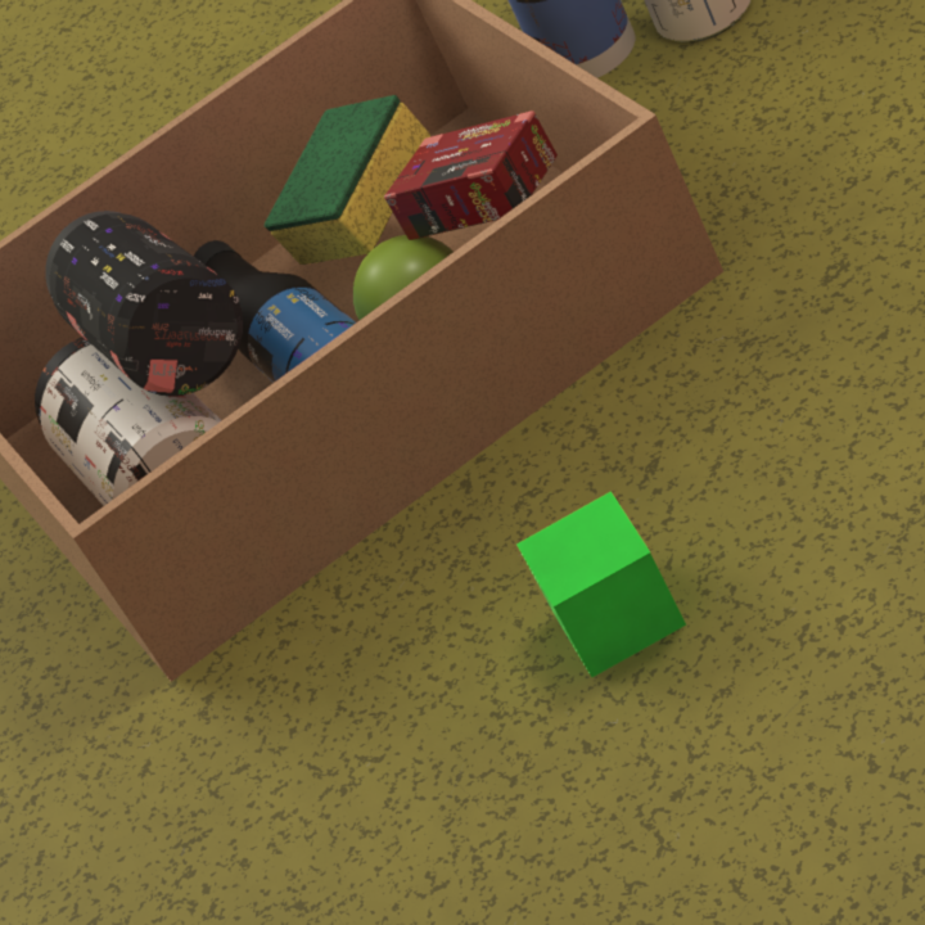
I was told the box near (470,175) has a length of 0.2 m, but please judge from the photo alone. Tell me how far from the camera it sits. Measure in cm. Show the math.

True size ≈ 10.3 cm
Edges: (386, 198), (556, 154)
Apparent size = √((556 - 386)² + (198 - 154)²) = 176 px
Focal length ≈ 2860 px
Depth = focal length · true size / apparent size = 2860 · 10.3 / 176 = 167.4 cm
